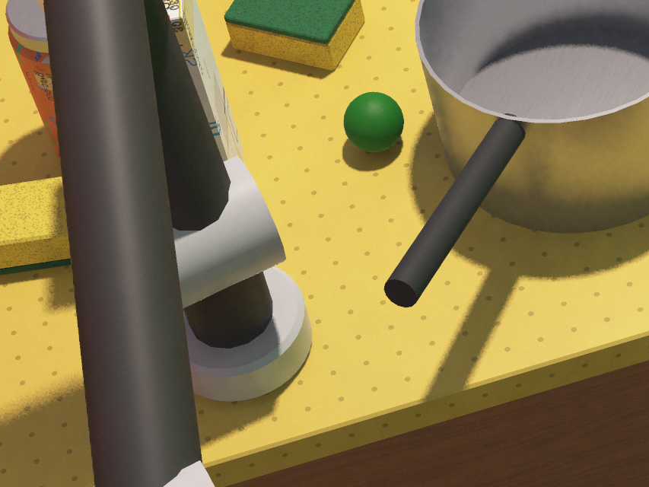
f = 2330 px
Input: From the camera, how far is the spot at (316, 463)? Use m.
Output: 2.63 m
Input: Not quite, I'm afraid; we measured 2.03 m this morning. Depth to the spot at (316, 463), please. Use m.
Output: 2.03 m
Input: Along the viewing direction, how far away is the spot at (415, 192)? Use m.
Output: 1.26 m
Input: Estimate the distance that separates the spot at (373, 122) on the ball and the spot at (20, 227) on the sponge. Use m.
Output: 0.2 m
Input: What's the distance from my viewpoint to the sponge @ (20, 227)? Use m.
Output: 1.26 m
